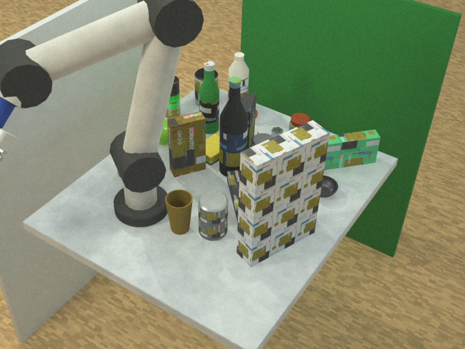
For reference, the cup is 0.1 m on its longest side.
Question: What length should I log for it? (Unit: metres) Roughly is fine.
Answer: It's 0.1 m long.

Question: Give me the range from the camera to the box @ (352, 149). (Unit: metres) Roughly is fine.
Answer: The camera is 1.6 m from the box @ (352, 149).

